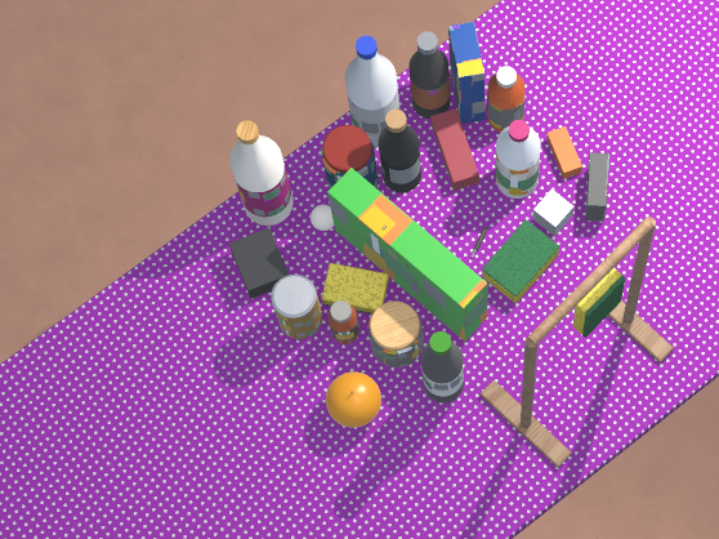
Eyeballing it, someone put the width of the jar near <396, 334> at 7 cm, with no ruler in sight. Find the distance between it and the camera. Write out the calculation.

Actual size ≈ 7.7 cm
Edges: (369, 338), (421, 330)
Size in the image = sqrt((421 - 369)^2 + (338 - 330)^2) = 53 px
Focal length ≈ 2110 px
Depth = focal length * actual size / size in the image = 2110 * 7.7 / 53 = 306.5 cm
